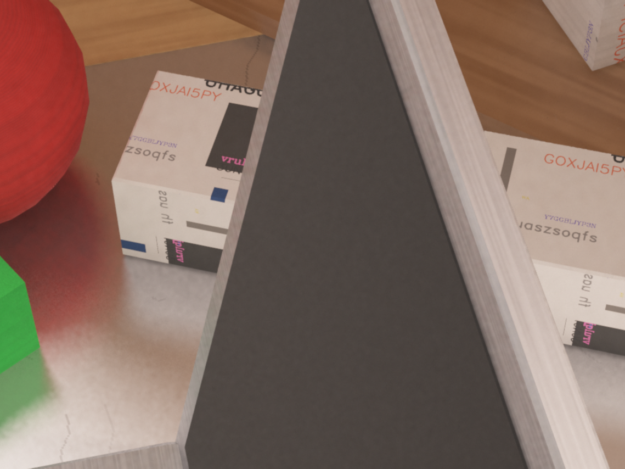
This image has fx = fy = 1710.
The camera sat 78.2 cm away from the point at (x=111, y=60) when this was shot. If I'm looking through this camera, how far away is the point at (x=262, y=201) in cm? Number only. 50.5
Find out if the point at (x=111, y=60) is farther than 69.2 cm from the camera Yes
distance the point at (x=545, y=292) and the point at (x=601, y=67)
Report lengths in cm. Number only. 14.1
